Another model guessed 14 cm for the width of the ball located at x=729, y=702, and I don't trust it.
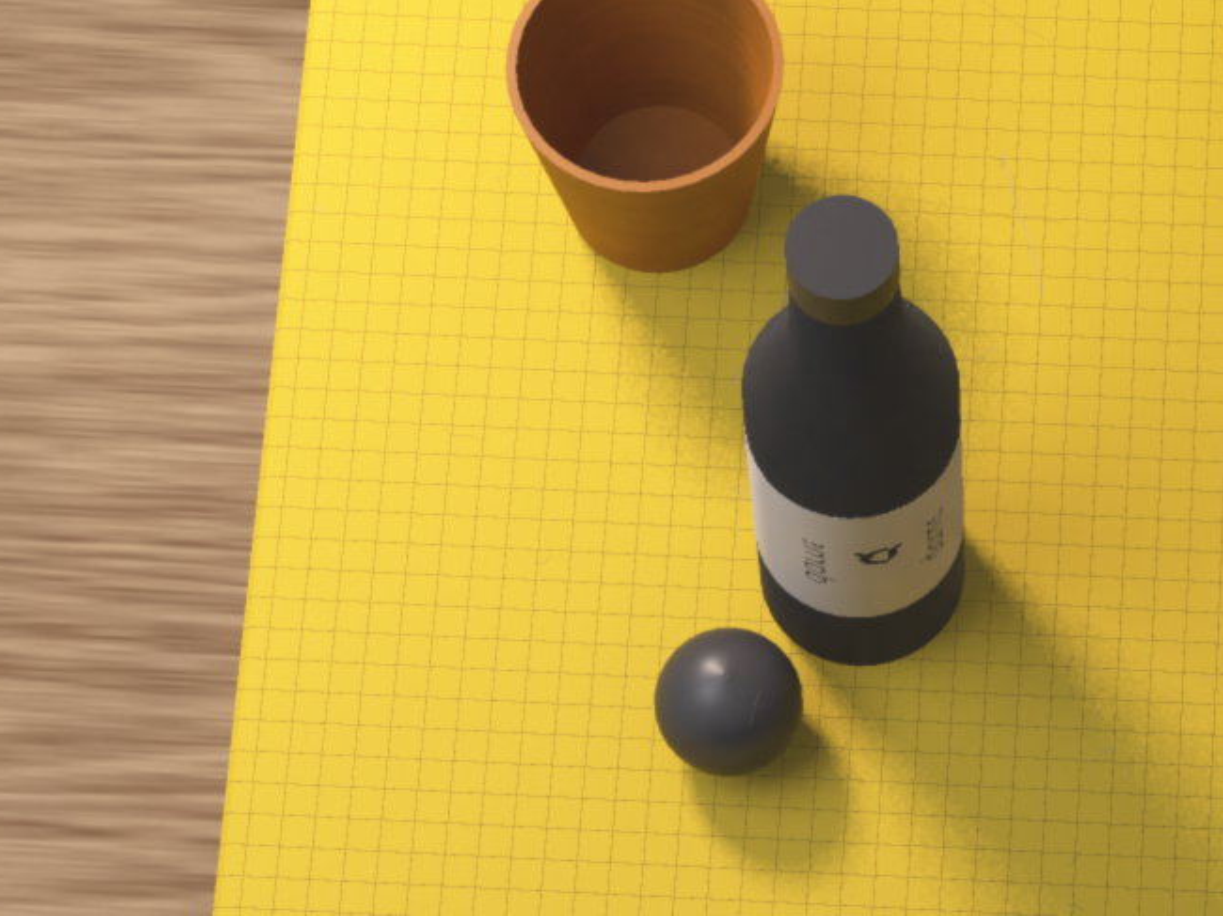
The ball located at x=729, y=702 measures 4 cm across.
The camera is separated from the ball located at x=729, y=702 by 192 cm.
